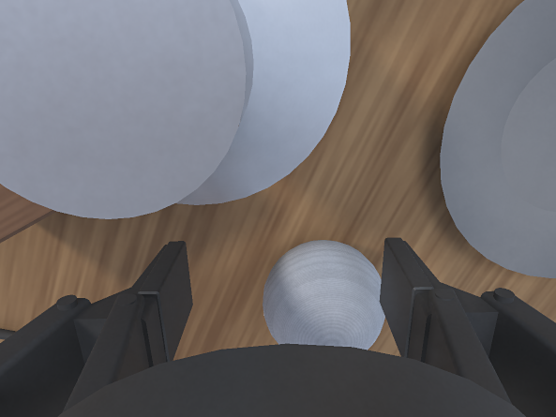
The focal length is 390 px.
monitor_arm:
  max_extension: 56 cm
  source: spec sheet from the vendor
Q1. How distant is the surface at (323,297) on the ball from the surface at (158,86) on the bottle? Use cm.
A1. The surface at (158,86) on the bottle and the surface at (323,297) on the ball are 13 cm apart.

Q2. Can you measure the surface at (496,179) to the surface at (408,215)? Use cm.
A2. The surface at (496,179) and the surface at (408,215) are 4 cm apart.

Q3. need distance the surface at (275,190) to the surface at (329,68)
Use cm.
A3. The vector from the surface at (275,190) to the surface at (329,68) has a length of 12 cm.

